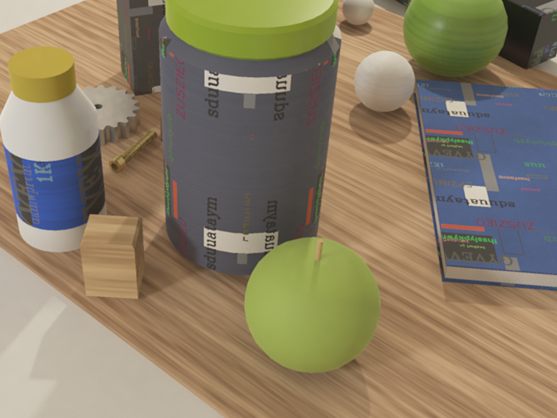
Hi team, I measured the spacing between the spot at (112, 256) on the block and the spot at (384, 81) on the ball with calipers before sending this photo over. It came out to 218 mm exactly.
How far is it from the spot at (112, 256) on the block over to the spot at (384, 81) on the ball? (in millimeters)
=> 218
